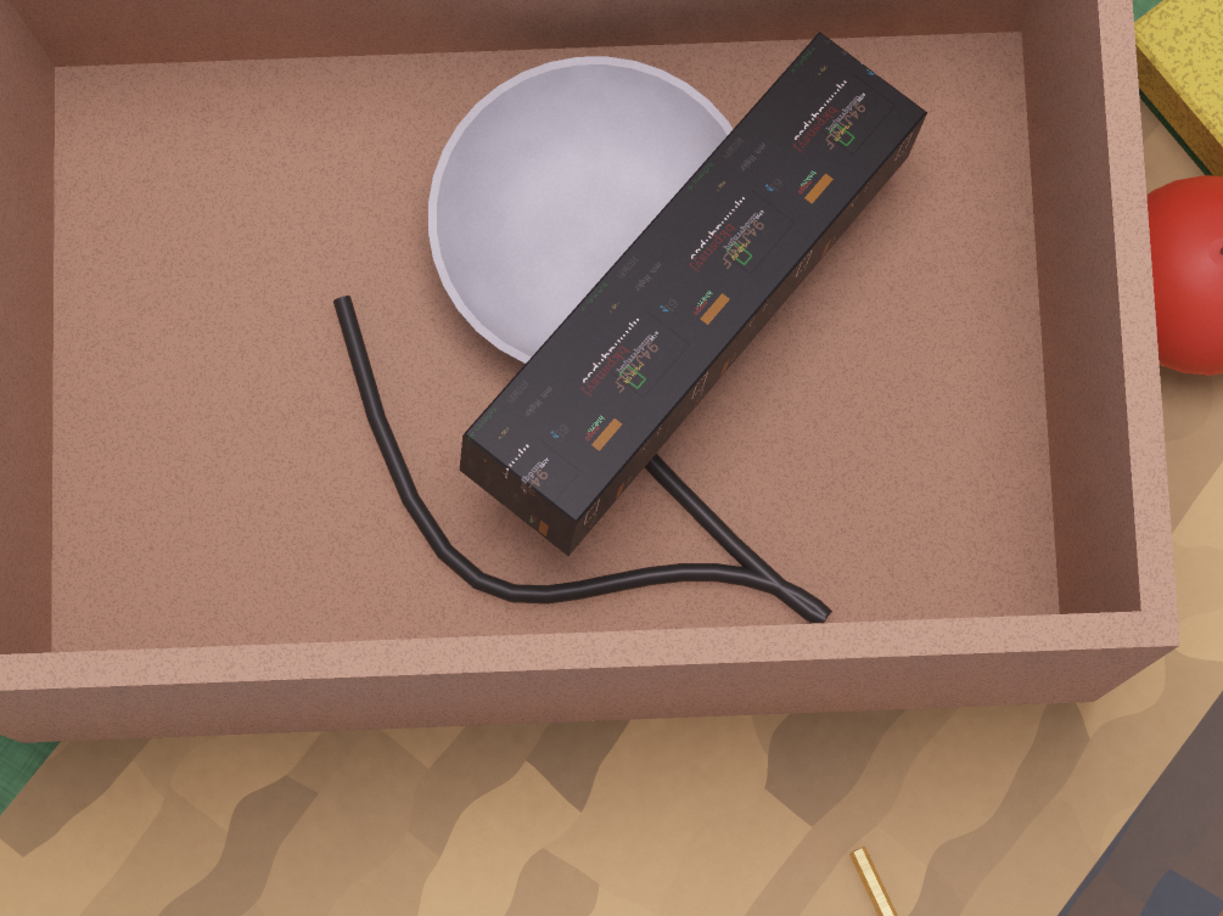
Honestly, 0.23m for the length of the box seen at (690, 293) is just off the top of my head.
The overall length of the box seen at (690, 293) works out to 0.2m.
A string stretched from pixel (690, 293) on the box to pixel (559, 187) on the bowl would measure 0.11m.
